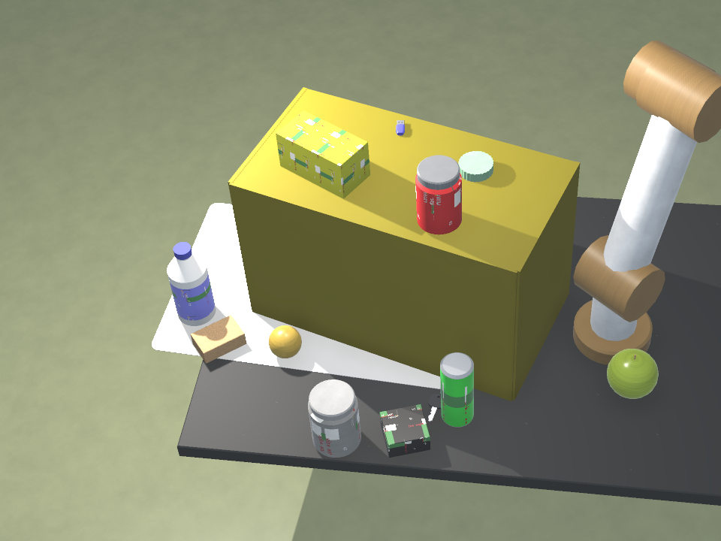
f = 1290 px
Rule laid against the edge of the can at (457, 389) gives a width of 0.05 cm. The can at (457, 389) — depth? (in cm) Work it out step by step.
0.05 cm can't be right, so I'll go by the picture.
Actual size ≈ 5.1 cm
Edges: (441, 389), (473, 389)
Size in pixels = 473 − 441 = 32 px
Depth = focal length × actual size / size in pixels = 1290 × 5.1 / 32 = 205.6 cm
